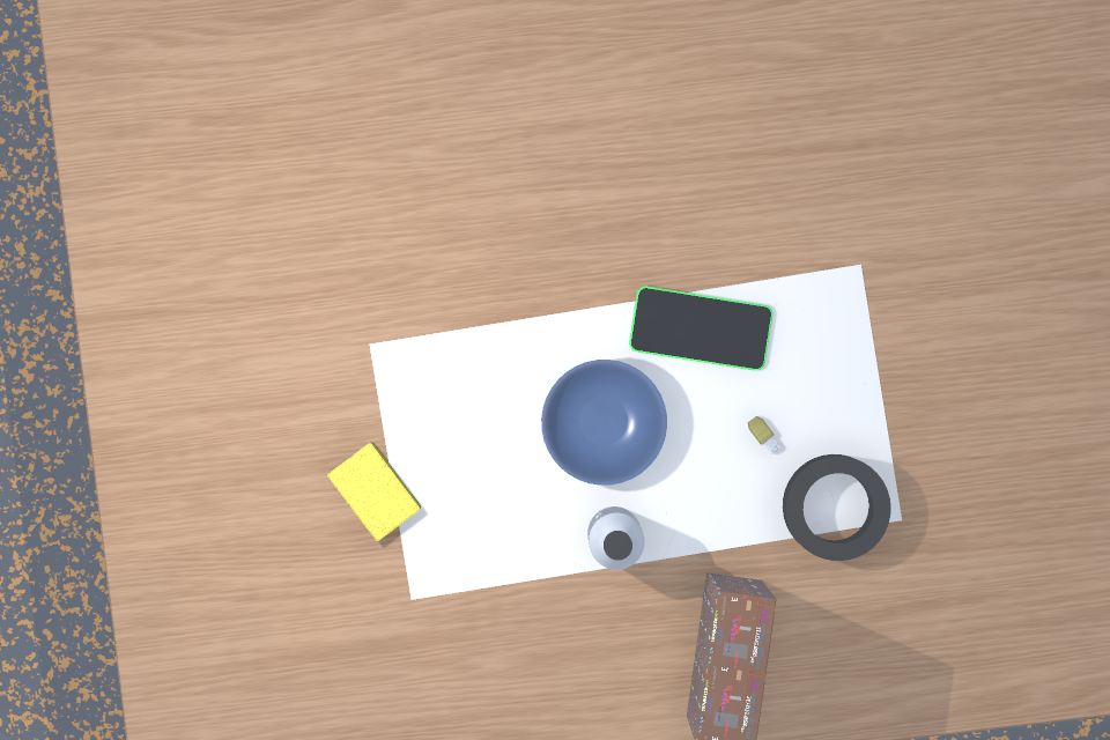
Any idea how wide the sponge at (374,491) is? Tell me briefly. Approximately 6 cm.
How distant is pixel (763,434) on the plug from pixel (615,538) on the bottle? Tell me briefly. Somewhere around 25 cm.
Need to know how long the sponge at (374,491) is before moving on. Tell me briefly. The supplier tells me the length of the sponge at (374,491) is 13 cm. 13 cm.
